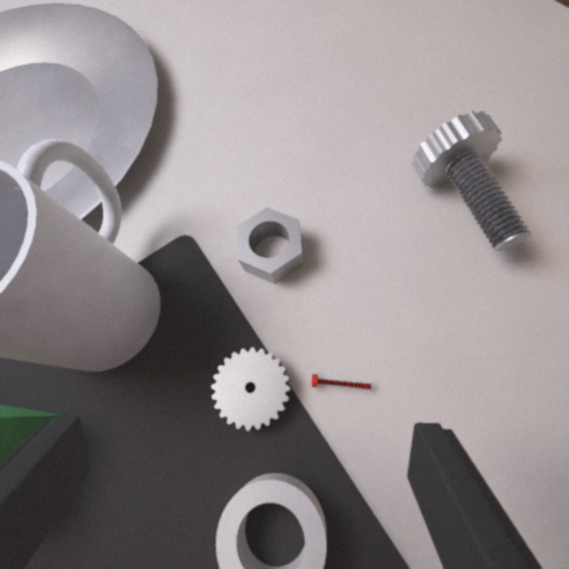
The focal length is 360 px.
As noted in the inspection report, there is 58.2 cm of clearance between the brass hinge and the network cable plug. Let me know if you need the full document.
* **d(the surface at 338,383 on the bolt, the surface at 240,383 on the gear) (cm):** 5.4
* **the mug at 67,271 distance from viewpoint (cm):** 14.7
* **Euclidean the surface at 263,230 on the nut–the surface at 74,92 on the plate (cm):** 21.6
